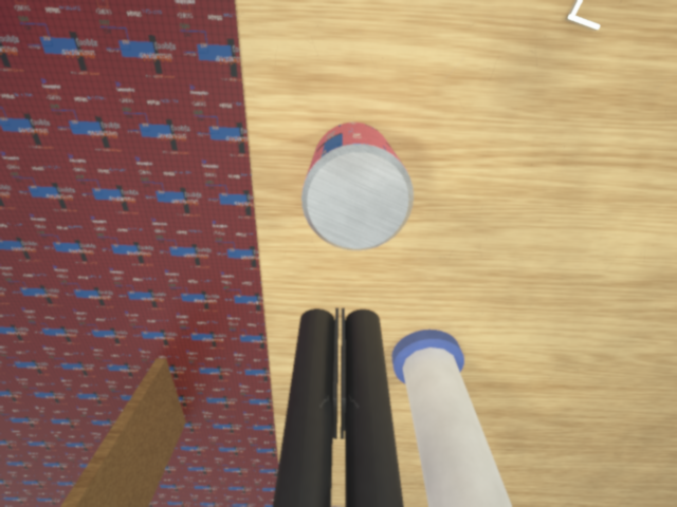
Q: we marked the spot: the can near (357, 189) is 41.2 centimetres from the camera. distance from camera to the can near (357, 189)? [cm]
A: 41.2 centimetres
